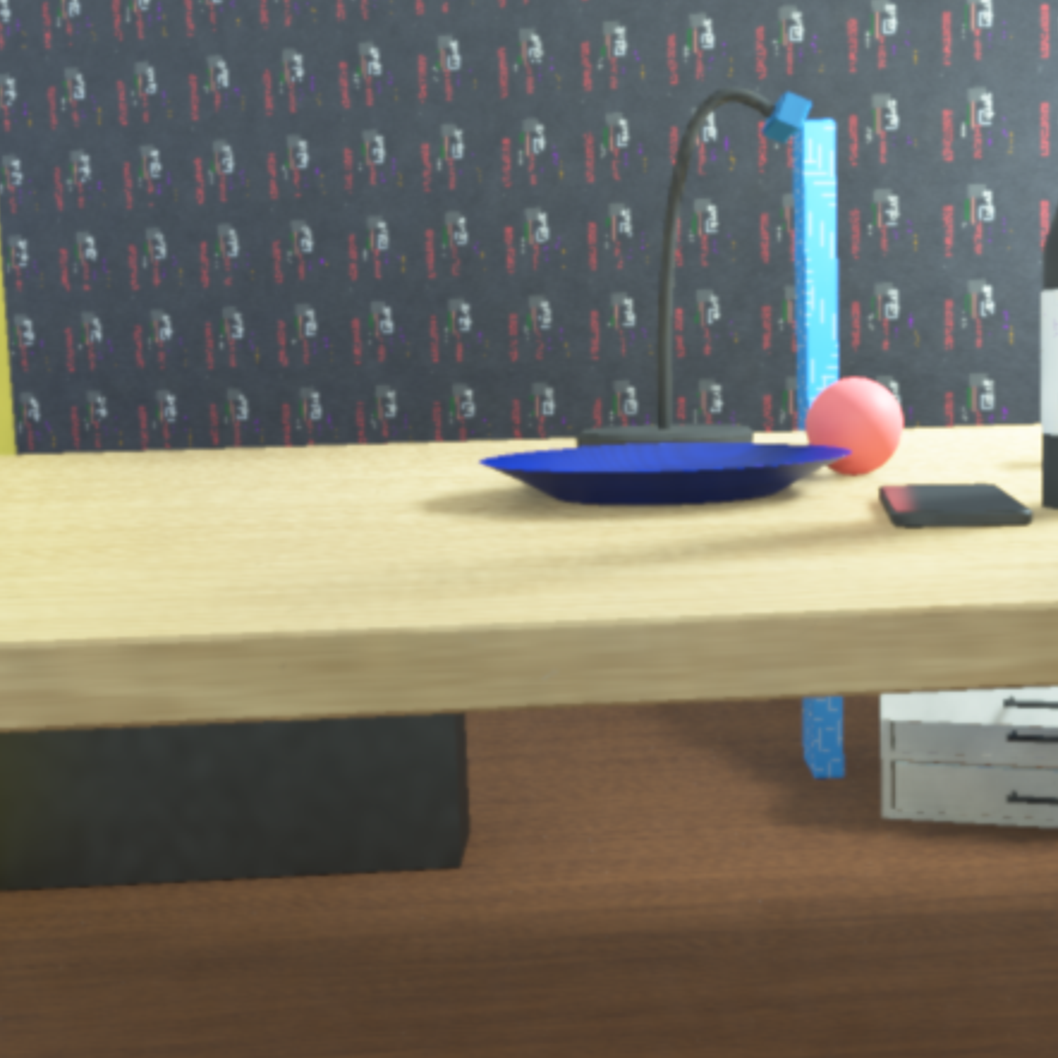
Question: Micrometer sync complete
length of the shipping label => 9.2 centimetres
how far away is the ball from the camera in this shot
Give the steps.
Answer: Actual size ≈ 6.3 cm
Edge pixels: (821, 392), (887, 458)
Apparent size = sqrt((887 - 821)^2 + (458 - 392)^2) = 93 px
Focal length ≈ 1400 px
Depth = focal length * actual size / apparent size = 1400 * 6.3 / 93 = 94.8 cm
